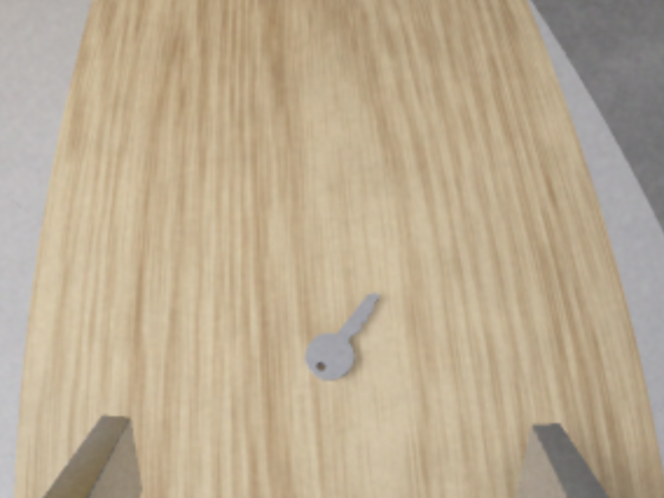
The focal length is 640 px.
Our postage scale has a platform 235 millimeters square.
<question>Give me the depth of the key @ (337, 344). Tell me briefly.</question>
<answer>Roughly 256 millimeters from the viewpoint.</answer>
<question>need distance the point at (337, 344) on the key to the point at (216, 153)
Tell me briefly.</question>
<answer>114 millimeters or so.</answer>
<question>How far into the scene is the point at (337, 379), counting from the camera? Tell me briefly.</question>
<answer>It's 253 millimeters away.</answer>
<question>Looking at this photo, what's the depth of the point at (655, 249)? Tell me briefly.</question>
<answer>It's roughly 290 millimeters from the lens.</answer>
